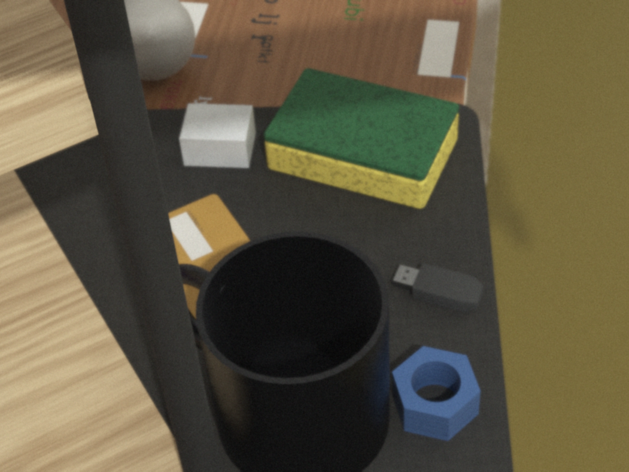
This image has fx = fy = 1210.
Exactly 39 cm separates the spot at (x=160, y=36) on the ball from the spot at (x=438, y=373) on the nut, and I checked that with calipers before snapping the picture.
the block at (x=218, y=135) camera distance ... 99 cm
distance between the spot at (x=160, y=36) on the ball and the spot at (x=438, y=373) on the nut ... 39 cm
